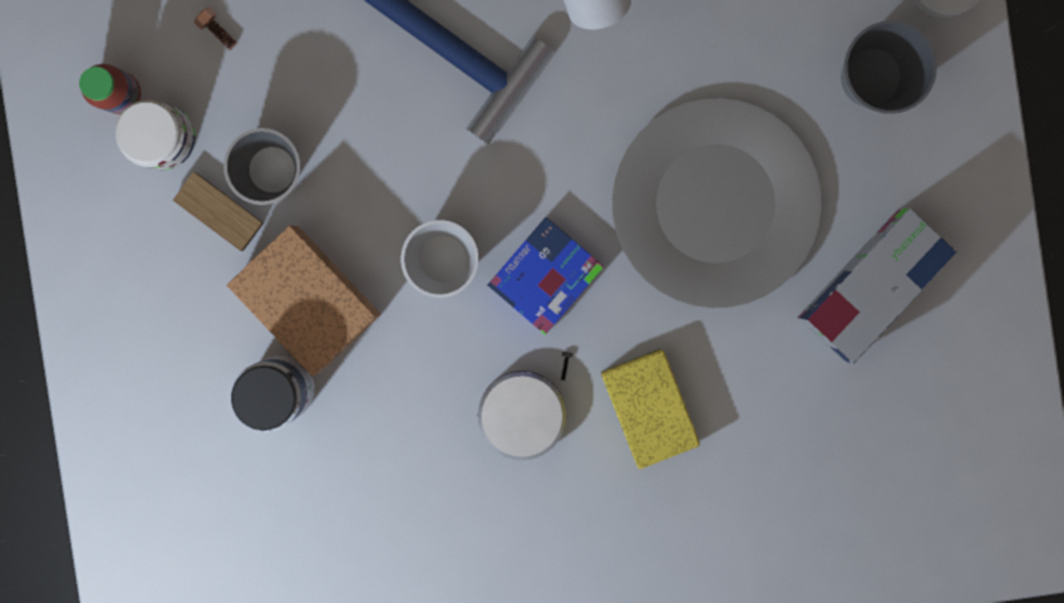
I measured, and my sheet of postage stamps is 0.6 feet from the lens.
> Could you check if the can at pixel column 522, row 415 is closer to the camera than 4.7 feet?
no
